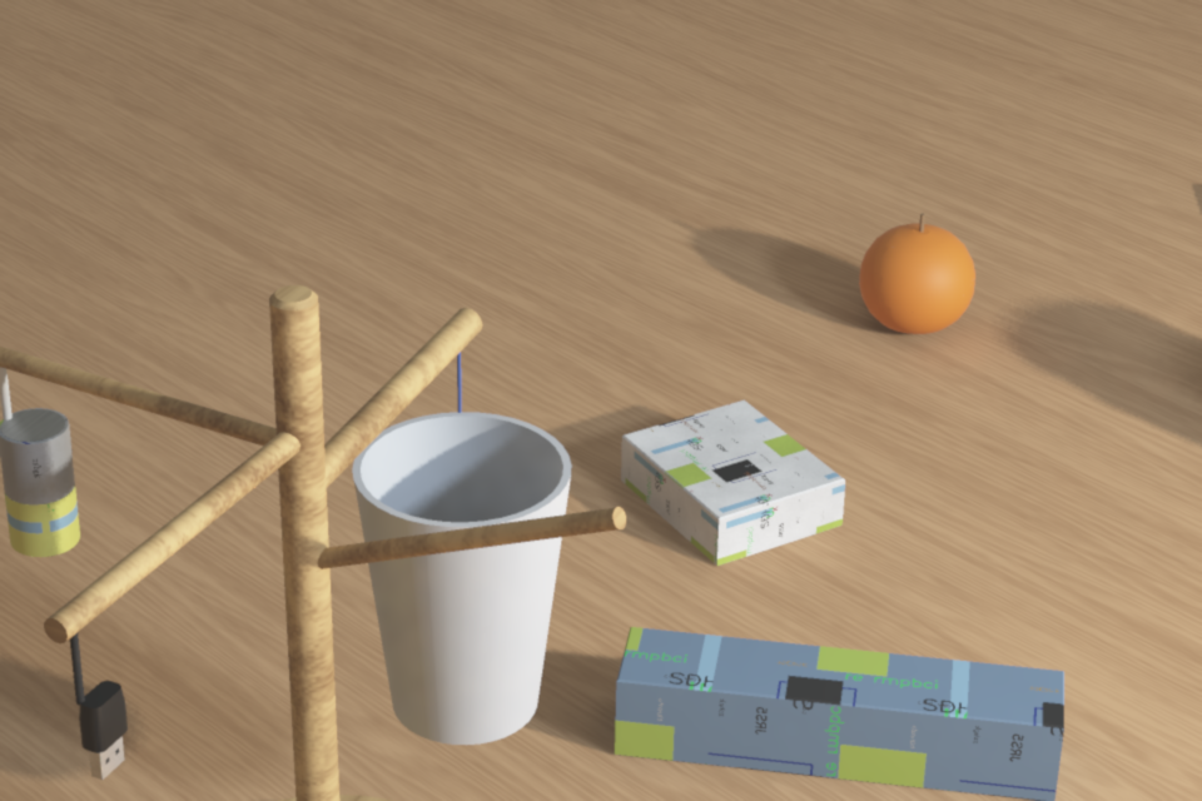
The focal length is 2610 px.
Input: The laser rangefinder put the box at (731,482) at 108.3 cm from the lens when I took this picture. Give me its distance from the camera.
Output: 108.3 cm
